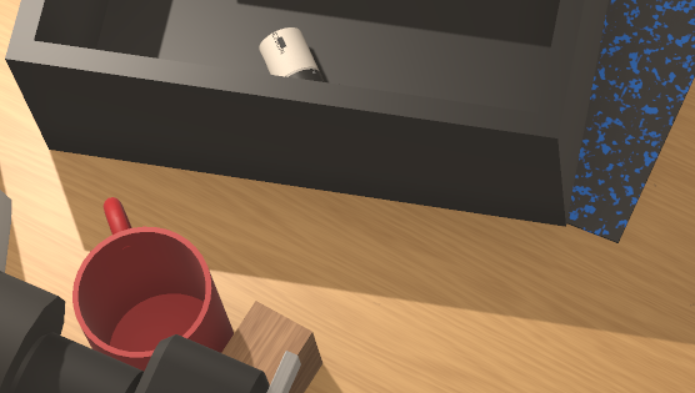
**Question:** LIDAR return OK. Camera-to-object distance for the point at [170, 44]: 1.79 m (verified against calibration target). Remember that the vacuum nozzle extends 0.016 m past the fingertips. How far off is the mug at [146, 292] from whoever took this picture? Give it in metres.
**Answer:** 1.72

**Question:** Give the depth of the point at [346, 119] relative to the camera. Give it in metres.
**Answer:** 1.64

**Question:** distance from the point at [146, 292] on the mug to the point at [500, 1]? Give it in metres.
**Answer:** 0.28

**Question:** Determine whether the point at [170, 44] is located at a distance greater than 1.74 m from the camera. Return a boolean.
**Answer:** true

